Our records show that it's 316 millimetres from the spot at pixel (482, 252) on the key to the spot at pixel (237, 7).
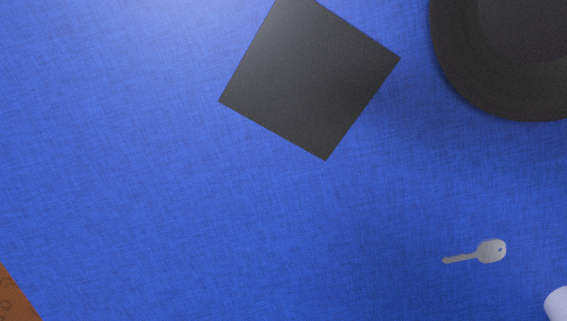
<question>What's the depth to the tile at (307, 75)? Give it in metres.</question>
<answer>0.339 metres.</answer>
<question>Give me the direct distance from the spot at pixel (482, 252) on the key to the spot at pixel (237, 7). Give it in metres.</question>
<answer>0.316 metres.</answer>
